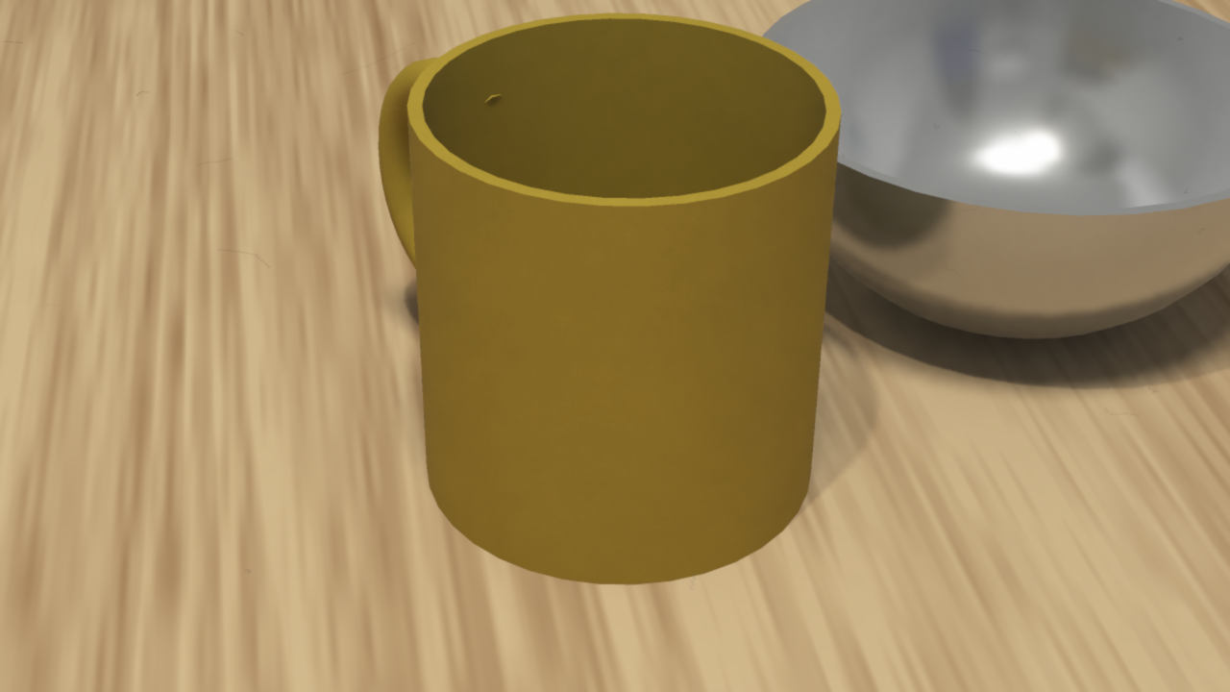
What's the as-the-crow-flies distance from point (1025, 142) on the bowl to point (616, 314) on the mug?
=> 21.5 cm
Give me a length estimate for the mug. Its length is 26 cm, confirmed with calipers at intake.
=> 26 cm
